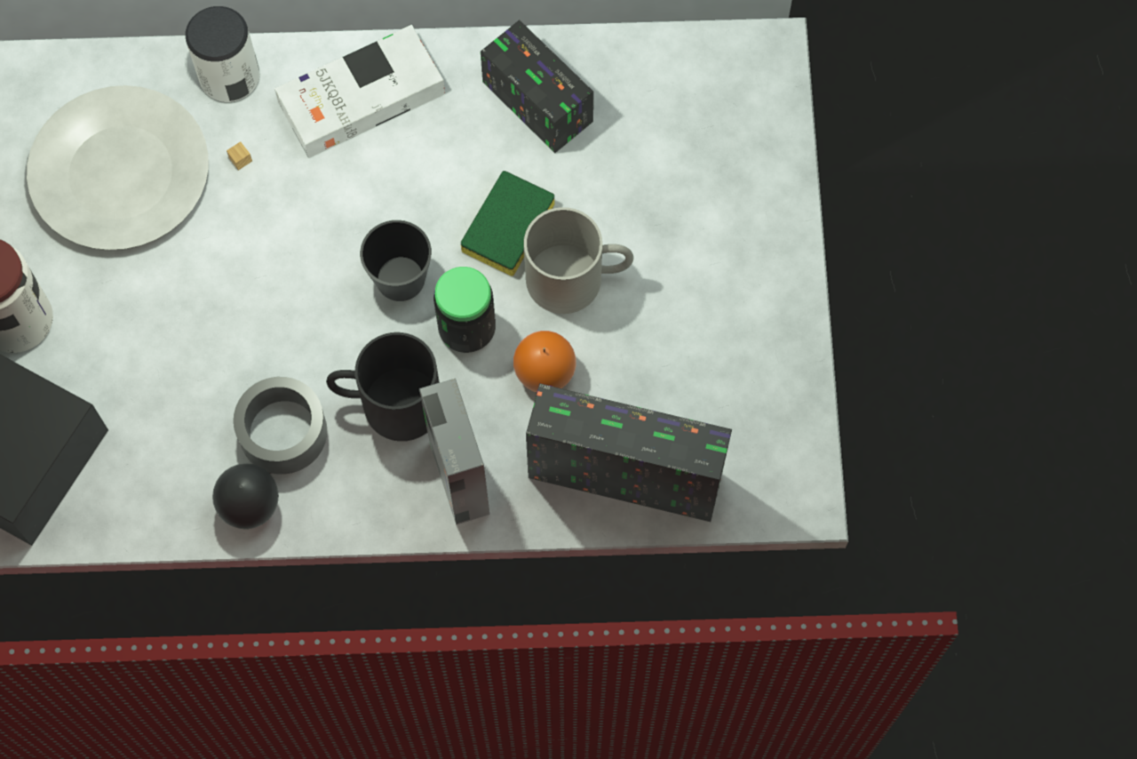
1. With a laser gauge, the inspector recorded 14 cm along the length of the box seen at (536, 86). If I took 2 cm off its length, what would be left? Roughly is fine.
12 cm.
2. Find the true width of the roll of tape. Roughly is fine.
9 cm.
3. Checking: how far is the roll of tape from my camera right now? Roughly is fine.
229 cm.
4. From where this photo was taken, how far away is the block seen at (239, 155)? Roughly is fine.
239 cm.
